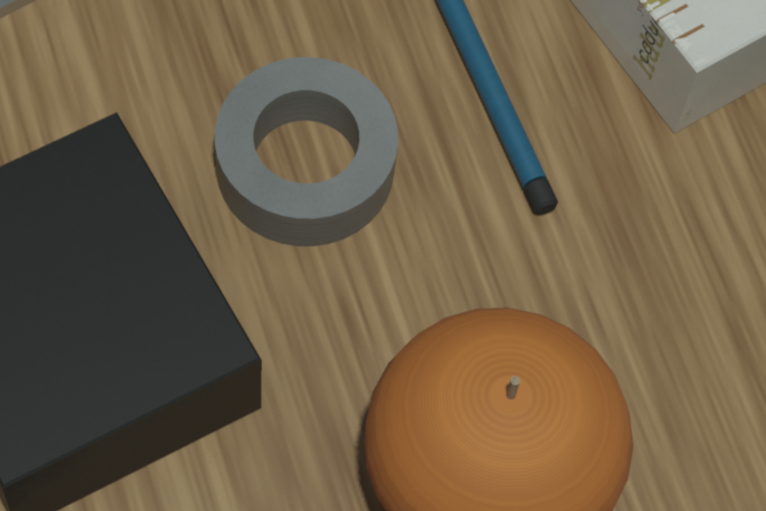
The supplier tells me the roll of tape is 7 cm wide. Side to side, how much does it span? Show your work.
Real size: about 7.0 cm (your figure)
Answer: 7.0 cm
